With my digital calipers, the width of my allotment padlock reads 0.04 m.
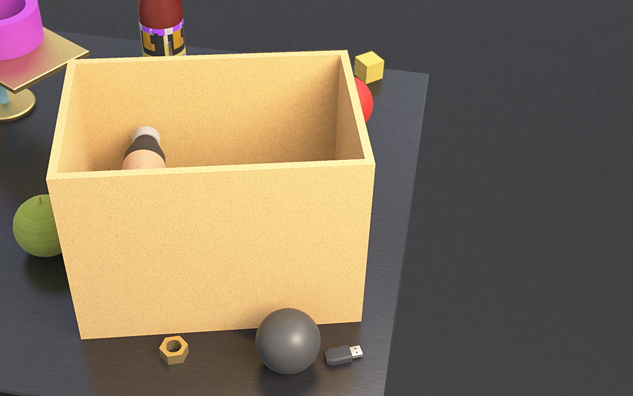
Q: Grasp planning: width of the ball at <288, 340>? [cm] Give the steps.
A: Distance from the camera ~ 90.0 cm
Edges: (255, 341), (320, 341)
Span in the image = 320 - 255 = 65 px
Focal length ~ 900 px
True span = distance from the camera * span in the image / focal length = 90.0 * 65 / 900 = 6.5 cm
